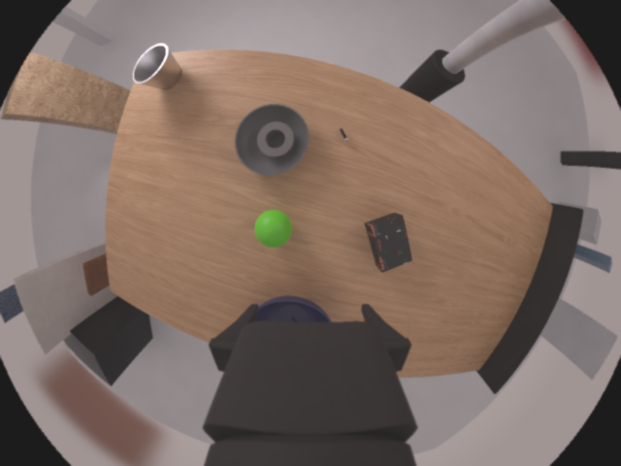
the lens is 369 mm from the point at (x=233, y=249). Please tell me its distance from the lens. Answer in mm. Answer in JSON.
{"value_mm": 369}
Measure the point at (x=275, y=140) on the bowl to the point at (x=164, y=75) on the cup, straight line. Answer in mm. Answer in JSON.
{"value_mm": 270}
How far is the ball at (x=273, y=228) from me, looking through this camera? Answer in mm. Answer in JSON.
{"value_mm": 300}
